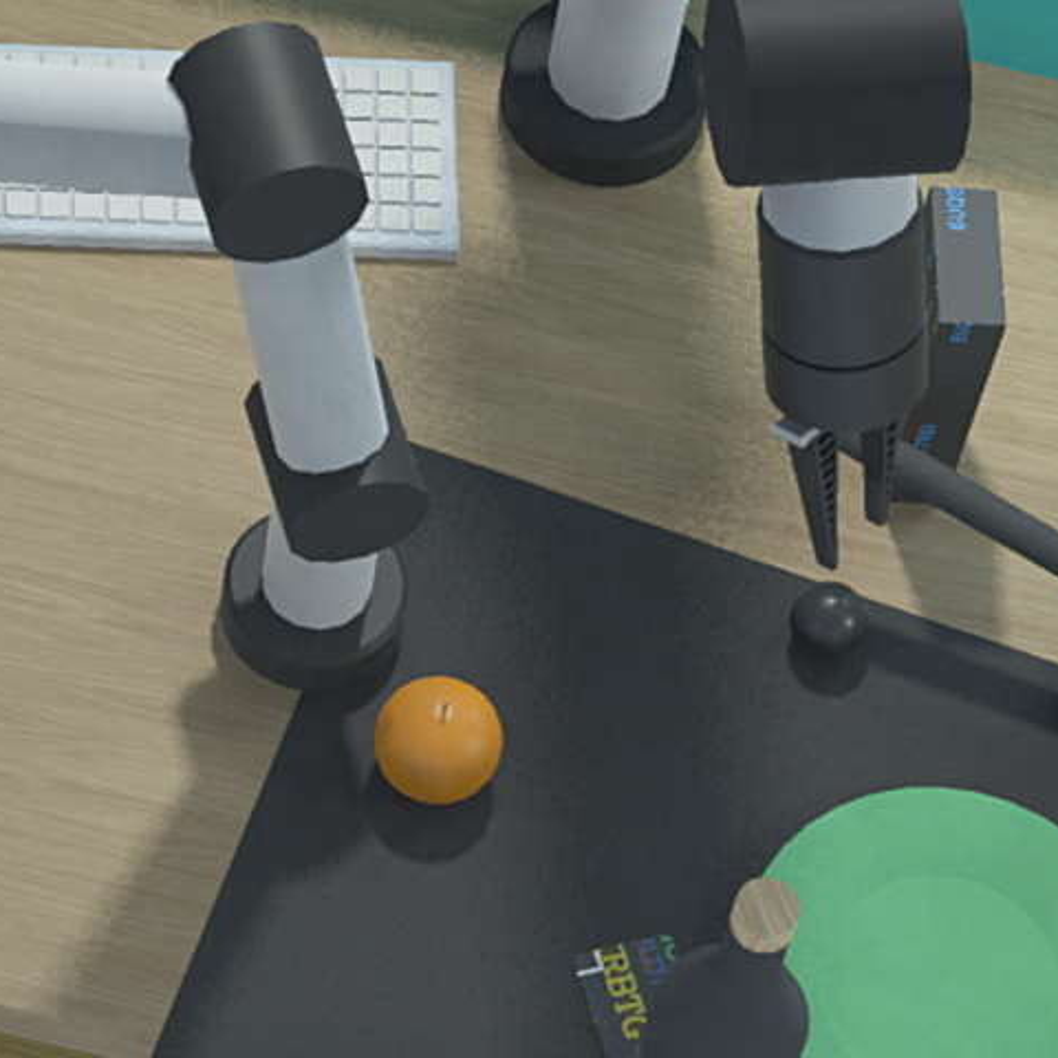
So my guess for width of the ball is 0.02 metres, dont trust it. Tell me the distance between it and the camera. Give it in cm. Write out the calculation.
Physical span ≈ 4.1 cm
Opposite edges: (794, 603), (863, 637)
Span in the image = √((863 - 794)² + (637 - 603)²) = 77 px
Focal length ≈ 5050 px
Depth = focal length · physical span / span in the image = 5050 · 4.1 / 77 = 268.9 cm
